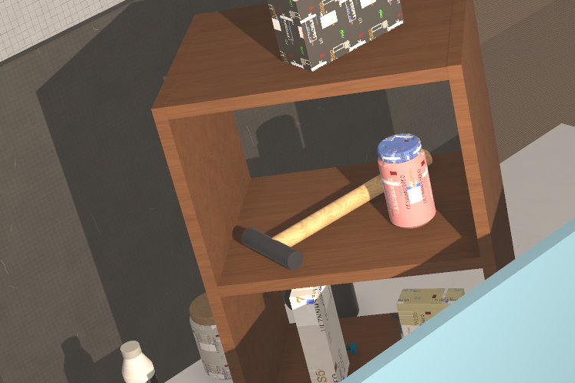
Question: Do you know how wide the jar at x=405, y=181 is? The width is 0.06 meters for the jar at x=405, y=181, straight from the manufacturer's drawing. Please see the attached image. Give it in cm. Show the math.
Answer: Physical size: about 6.0 cm (given)
Answer: 6.0 cm
